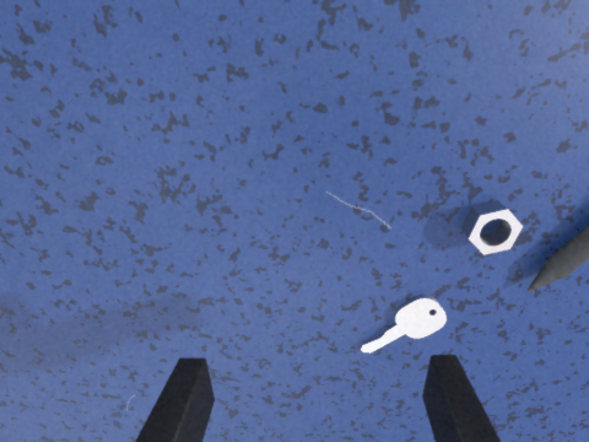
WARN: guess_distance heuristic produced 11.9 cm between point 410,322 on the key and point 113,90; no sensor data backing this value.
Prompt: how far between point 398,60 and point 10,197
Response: 17.2 cm

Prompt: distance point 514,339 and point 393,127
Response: 13.3 cm

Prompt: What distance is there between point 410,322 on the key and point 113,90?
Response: 16.4 cm

